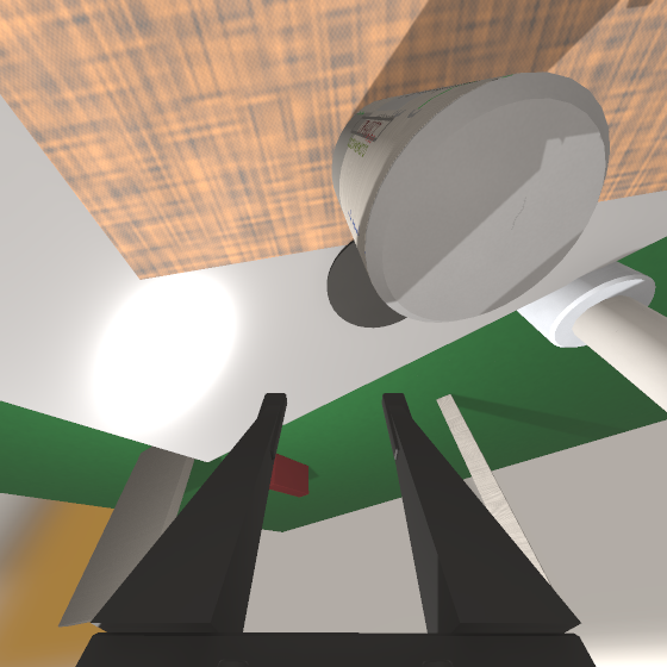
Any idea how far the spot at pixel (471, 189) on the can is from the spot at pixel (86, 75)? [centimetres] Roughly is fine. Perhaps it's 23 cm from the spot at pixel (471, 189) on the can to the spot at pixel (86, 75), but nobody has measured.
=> 19
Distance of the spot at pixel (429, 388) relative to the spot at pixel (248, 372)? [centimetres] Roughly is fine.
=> 197
